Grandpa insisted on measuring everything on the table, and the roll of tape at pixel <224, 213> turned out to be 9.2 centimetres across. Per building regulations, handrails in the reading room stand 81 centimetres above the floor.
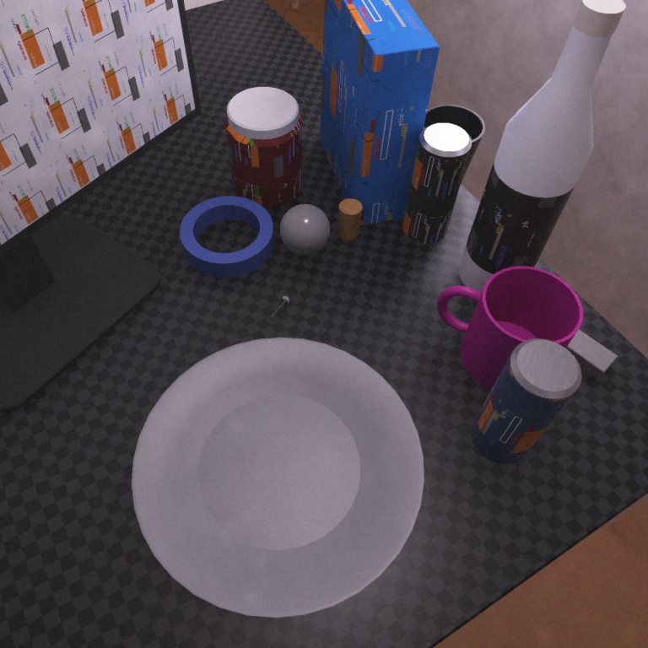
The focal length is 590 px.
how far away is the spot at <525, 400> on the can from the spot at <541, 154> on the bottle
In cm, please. It comes to 18.3 centimetres.
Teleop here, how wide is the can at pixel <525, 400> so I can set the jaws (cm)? 4.4 centimetres
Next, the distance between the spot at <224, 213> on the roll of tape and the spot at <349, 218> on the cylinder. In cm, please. It comes to 13.3 centimetres.
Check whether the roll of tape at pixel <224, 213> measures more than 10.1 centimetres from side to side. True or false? False.
